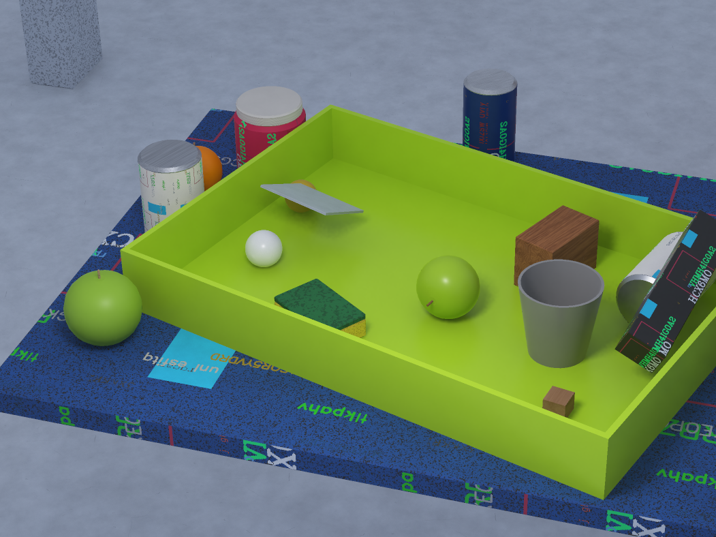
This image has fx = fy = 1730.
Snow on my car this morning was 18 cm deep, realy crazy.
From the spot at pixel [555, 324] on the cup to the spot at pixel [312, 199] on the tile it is 37 cm.
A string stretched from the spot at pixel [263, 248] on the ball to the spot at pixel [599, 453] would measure 52 cm.
